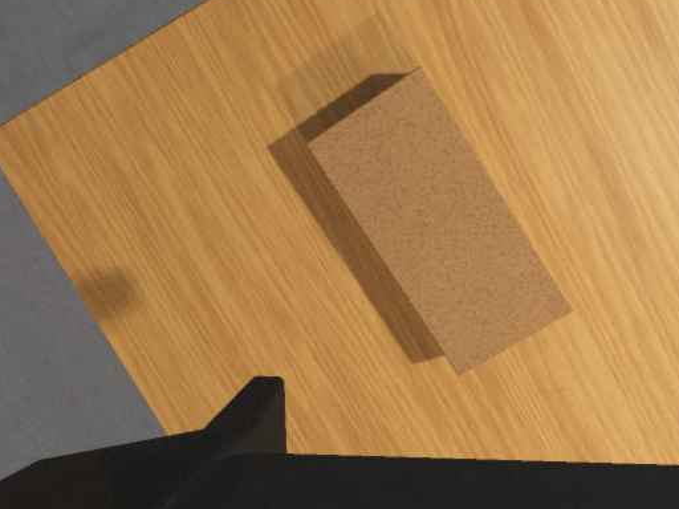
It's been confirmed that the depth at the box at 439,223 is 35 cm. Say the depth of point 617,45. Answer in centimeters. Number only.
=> 34.5
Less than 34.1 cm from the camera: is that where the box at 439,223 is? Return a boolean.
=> false
